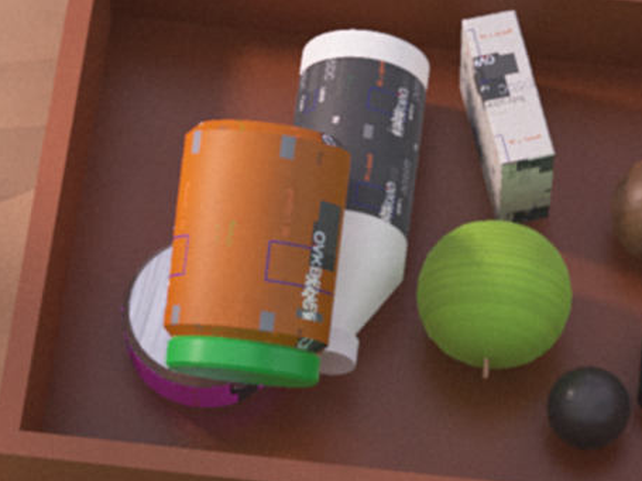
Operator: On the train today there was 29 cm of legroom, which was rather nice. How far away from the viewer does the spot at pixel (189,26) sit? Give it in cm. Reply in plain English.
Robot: The spot at pixel (189,26) has a depth from the camera of 190 cm.
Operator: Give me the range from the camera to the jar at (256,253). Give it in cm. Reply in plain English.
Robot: The depth of the jar at (256,253) is 170 cm.
